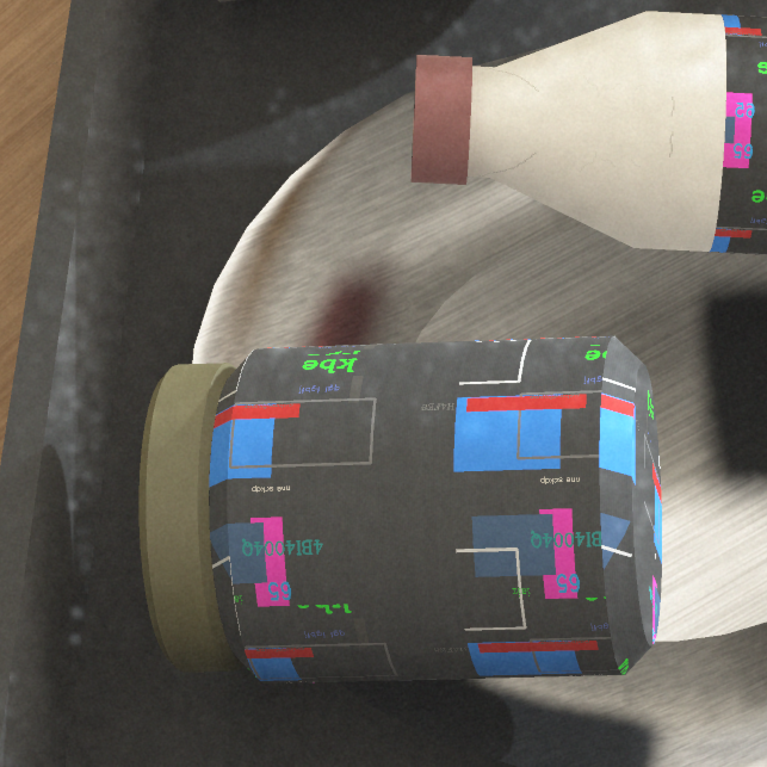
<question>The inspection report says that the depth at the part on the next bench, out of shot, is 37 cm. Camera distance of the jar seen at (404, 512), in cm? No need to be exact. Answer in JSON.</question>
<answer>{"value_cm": 76}</answer>
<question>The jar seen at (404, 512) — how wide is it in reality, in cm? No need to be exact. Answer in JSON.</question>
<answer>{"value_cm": 7}</answer>
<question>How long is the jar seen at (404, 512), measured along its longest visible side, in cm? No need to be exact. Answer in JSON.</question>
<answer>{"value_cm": 11}</answer>
